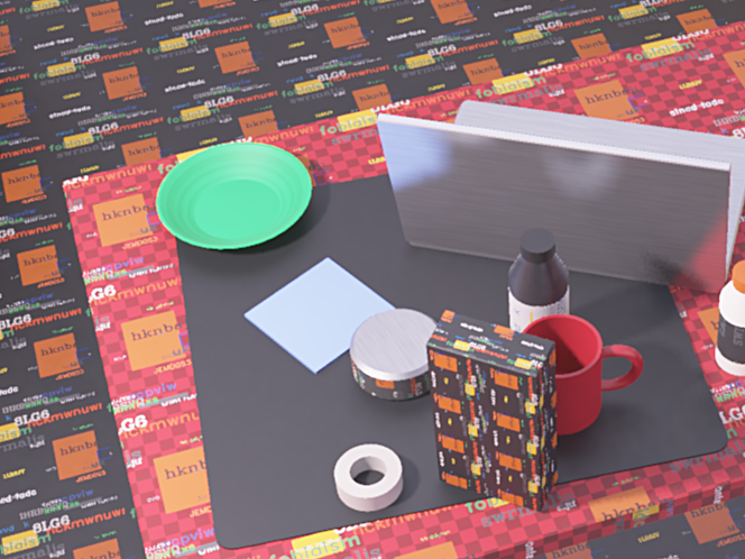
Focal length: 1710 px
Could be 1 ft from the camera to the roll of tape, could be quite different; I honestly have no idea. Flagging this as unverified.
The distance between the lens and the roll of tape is 4.7 ft.
